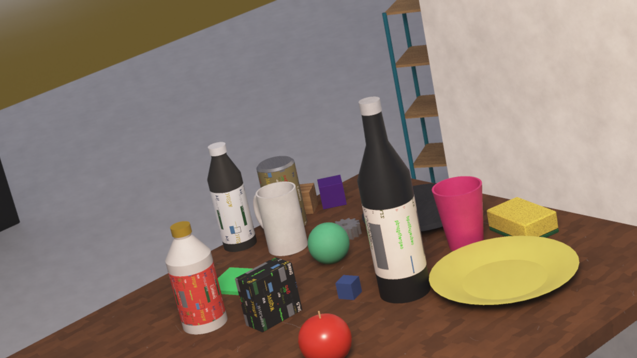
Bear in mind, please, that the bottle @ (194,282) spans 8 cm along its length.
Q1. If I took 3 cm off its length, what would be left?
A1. 5 cm

